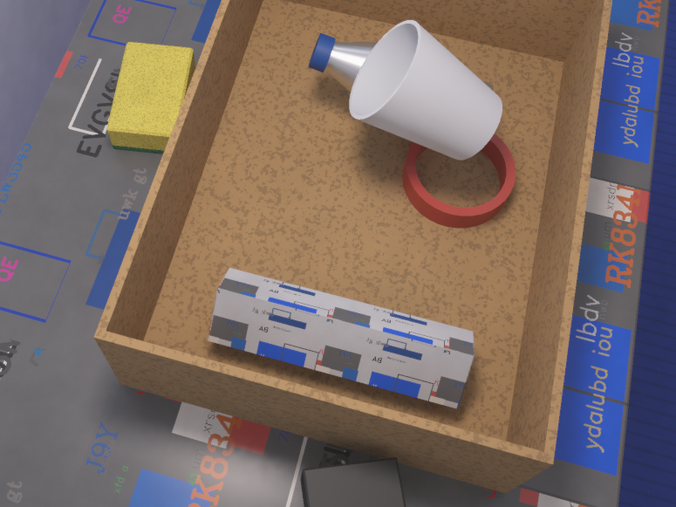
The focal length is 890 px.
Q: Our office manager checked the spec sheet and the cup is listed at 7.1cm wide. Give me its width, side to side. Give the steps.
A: Physical size ≈ 7.1 cm (given)
There's nothing to calculate: the width is 7.1 cm.
